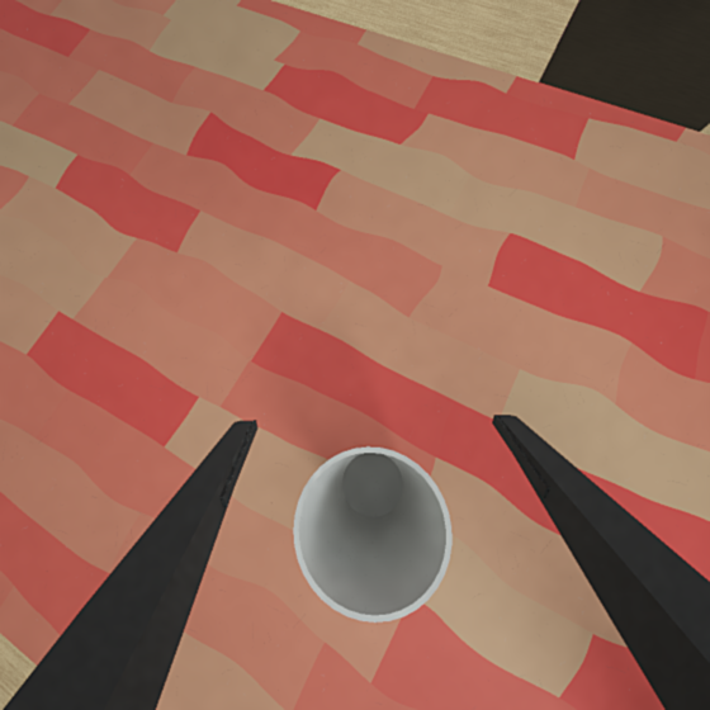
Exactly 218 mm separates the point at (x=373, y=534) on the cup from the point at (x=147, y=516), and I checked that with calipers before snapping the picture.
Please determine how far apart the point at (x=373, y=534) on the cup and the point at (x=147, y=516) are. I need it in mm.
Straight line: 218 mm.
